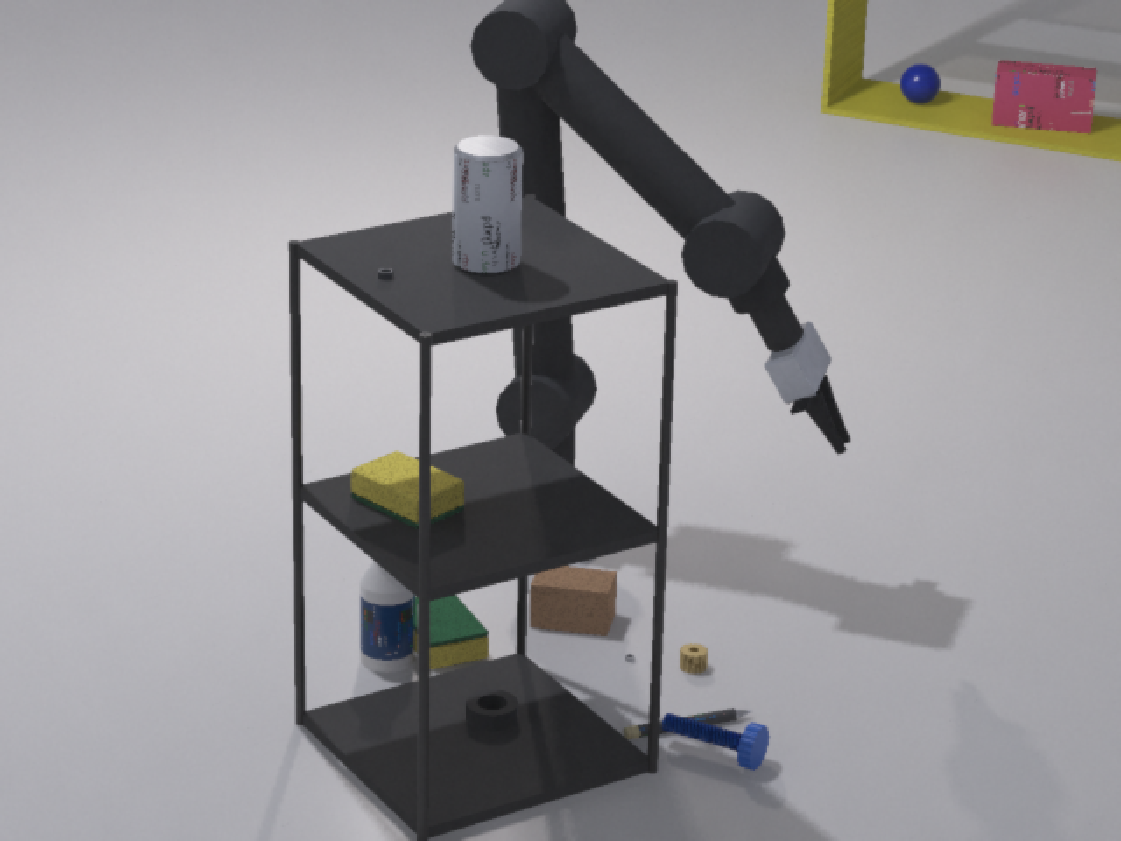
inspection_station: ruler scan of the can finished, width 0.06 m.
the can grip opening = 0.06 m
